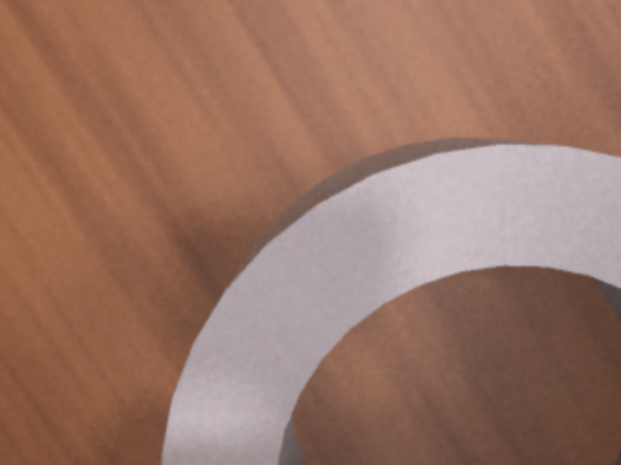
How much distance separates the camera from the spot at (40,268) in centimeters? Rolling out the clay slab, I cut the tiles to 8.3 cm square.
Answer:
The depth is 17.5 cm.
